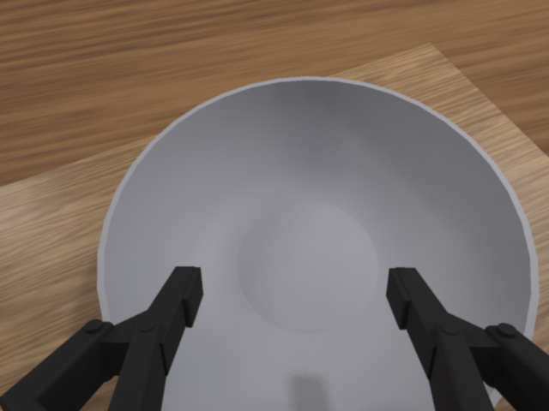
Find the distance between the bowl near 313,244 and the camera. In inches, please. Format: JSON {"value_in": 8.6}
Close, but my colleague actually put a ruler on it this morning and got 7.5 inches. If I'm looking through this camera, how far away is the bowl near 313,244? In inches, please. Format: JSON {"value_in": 7.5}
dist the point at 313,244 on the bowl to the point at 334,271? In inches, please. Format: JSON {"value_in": 0.7}
